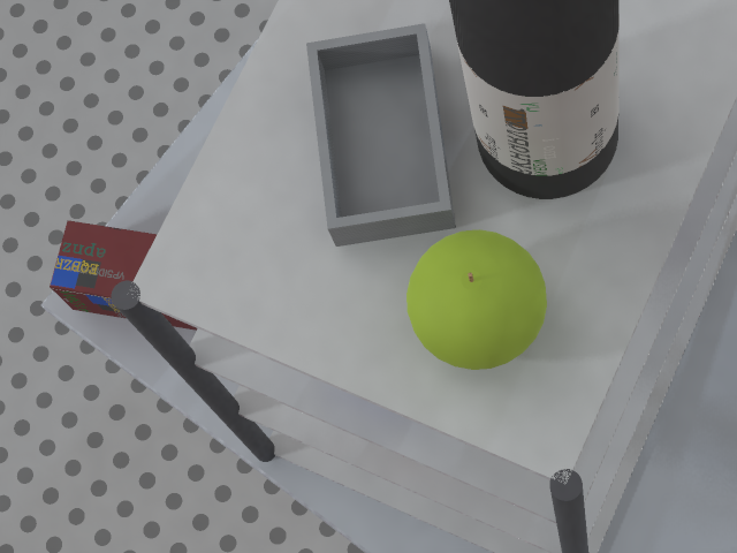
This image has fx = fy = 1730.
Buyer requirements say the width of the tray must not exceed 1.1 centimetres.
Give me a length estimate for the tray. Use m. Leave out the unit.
0.129
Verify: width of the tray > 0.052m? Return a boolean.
true
